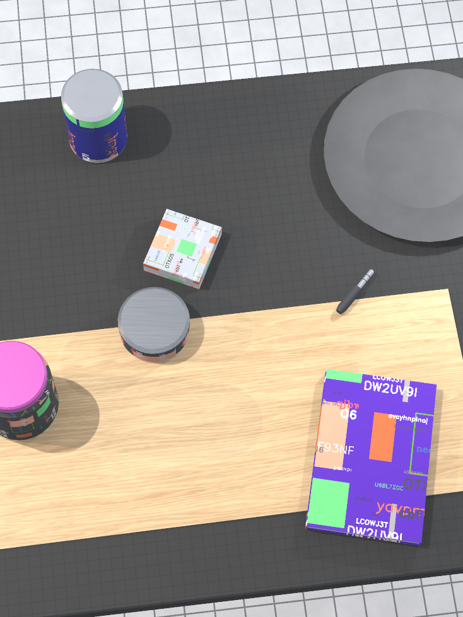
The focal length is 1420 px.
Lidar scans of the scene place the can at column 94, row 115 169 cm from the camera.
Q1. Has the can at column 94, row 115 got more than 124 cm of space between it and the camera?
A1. yep

